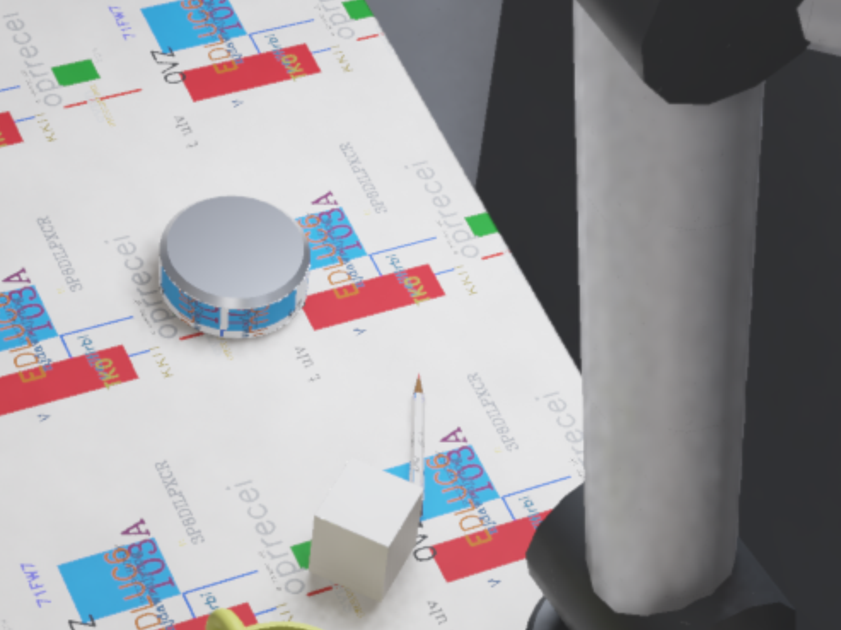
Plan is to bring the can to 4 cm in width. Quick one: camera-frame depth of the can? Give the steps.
True span ≈ 8.4 cm
Edges: (159, 266), (309, 266)
Span in pixels = 309 − 159 = 150 px
Focal length ≈ 3060 px
Depth = focal length × true span / span in pixels = 3060 × 8.4 / 150 = 171.4 cm
